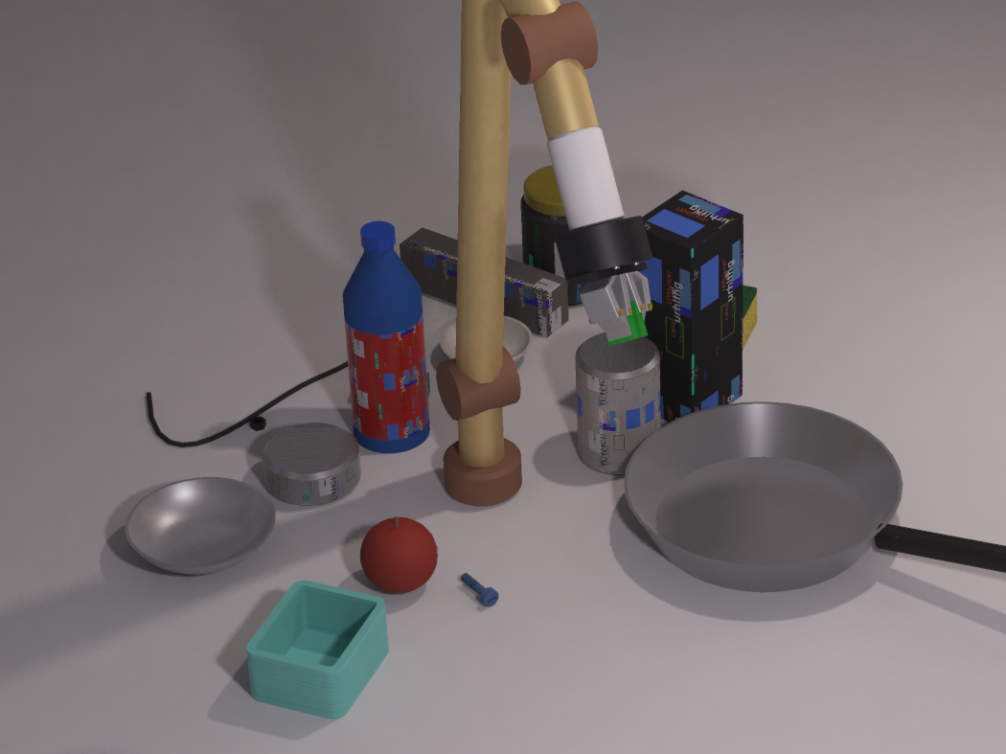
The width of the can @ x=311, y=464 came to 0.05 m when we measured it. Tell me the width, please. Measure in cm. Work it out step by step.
Real span ≈ 5.0 cm (from the question)
So the width is 5.0 cm.
